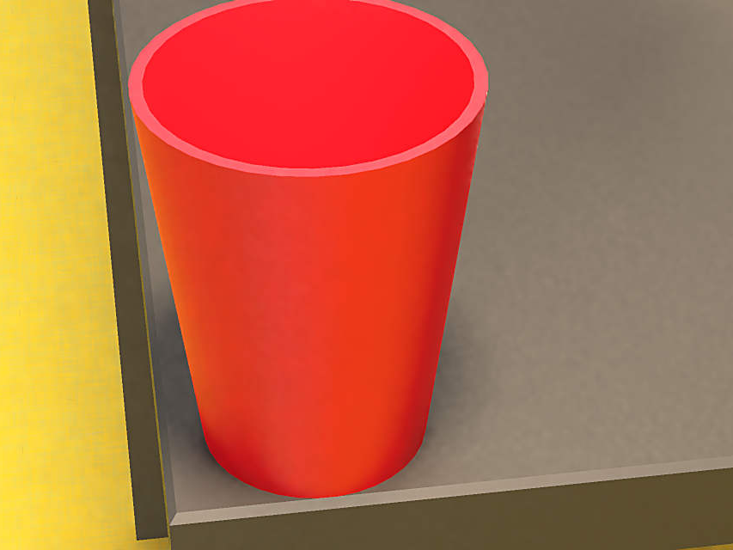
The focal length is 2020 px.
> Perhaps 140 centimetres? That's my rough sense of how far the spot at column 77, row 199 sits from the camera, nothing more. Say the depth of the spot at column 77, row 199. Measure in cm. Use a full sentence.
Along the camera's viewing axis, the spot at column 77, row 199 is 203 centimetres out.
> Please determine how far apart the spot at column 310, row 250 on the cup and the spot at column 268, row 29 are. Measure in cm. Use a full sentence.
The vector from the spot at column 310, row 250 on the cup to the spot at column 268, row 29 has a length of 7.3 centimetres.
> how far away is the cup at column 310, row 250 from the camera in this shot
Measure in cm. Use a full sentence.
The cup at column 310, row 250 is at a depth of 42.7 centimetres.
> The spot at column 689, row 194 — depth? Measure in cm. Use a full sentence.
The spot at column 689, row 194 sits 58.7 centimetres from the camera.
